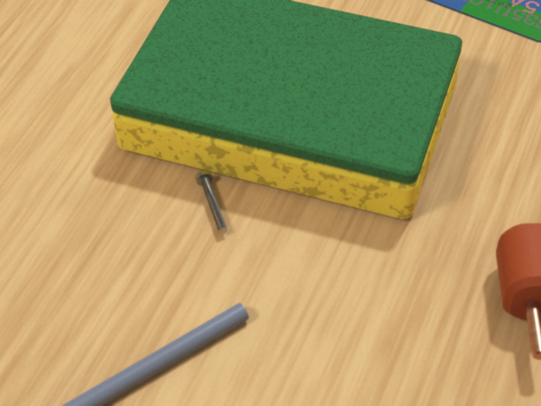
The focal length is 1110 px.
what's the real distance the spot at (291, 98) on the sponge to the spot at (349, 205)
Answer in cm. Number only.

4

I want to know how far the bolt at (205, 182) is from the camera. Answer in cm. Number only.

36.9

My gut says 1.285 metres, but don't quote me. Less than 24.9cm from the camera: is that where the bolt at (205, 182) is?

No.

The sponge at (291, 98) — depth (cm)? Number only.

36.5

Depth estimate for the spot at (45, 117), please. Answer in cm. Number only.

39.5

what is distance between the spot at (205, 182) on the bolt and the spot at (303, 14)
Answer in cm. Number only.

7.2

